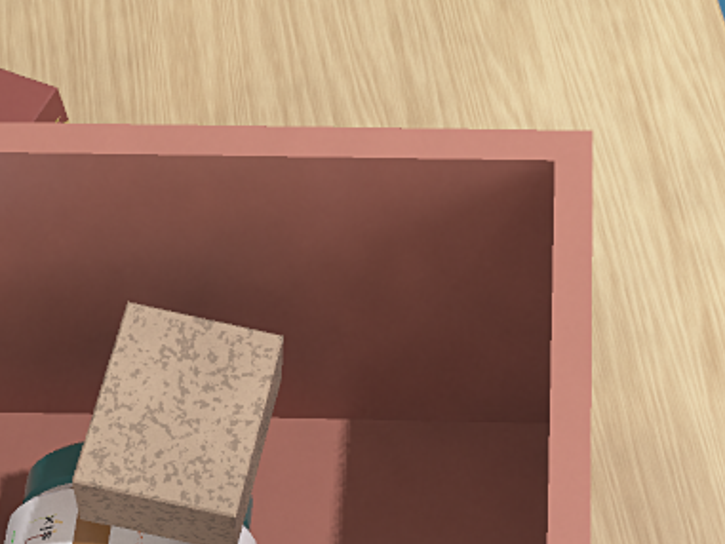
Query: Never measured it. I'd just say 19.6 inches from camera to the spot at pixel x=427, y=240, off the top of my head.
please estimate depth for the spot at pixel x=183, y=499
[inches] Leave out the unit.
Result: 22.8
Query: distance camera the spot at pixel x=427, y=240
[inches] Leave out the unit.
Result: 24.1
